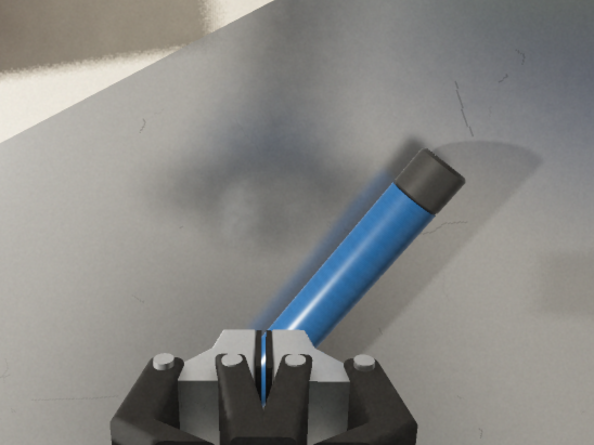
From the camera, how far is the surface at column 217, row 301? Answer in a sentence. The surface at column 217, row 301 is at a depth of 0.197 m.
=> It's 0.197 m away.
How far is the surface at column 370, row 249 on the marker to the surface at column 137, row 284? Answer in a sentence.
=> It comes to 0.083 m.
